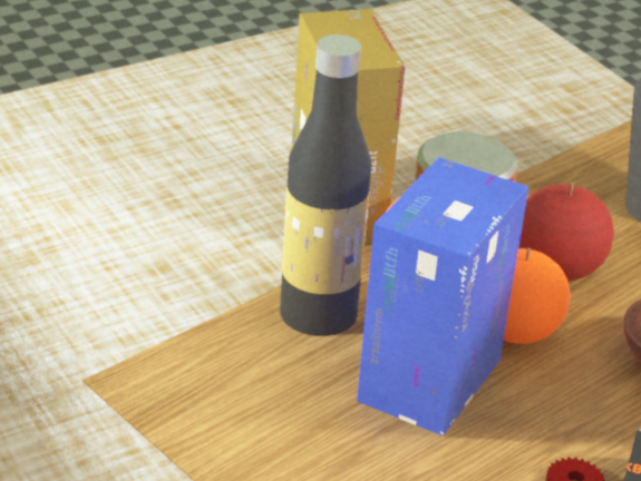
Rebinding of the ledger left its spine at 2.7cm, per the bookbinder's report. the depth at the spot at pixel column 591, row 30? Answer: 346.8cm
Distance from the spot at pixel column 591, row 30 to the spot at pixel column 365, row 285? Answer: 231.8cm
